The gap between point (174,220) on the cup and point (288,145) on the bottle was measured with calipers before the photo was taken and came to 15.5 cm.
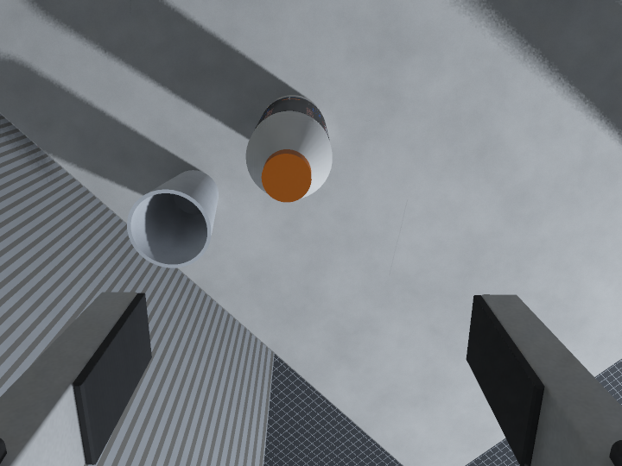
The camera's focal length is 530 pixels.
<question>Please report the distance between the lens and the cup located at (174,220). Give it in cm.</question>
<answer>38.8</answer>
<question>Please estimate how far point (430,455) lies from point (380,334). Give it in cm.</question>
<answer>14.2</answer>
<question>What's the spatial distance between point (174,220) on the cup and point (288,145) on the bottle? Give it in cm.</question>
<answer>15.5</answer>
